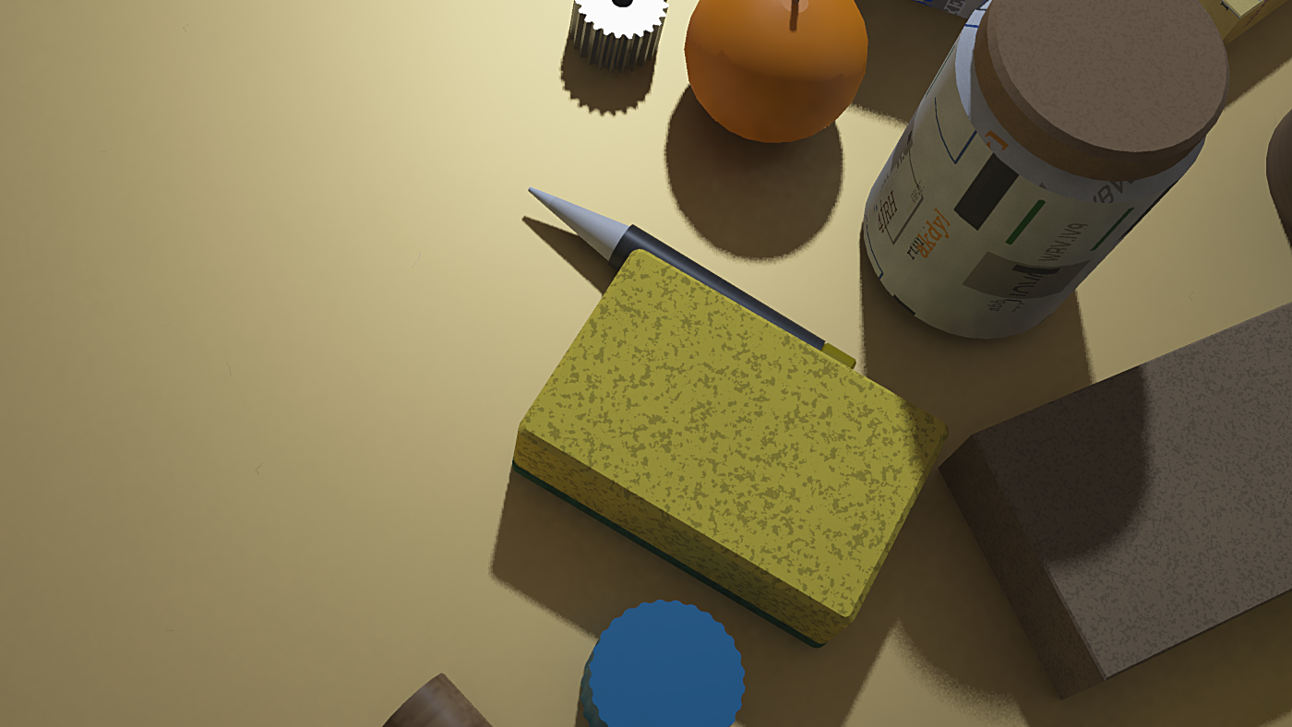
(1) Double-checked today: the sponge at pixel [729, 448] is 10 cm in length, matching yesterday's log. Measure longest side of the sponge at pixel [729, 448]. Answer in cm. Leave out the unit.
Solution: 10
